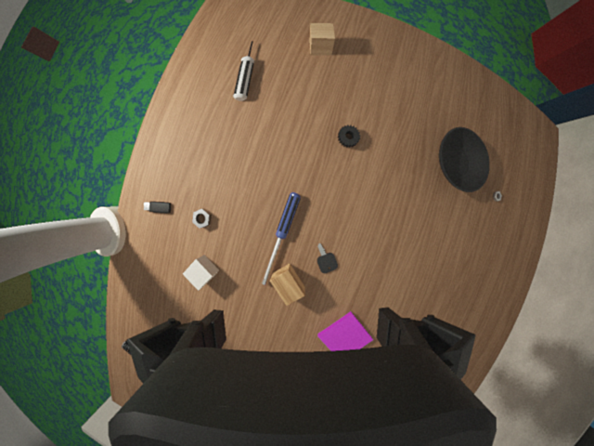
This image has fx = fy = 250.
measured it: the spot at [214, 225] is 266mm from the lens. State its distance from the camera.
Depth: 266mm.
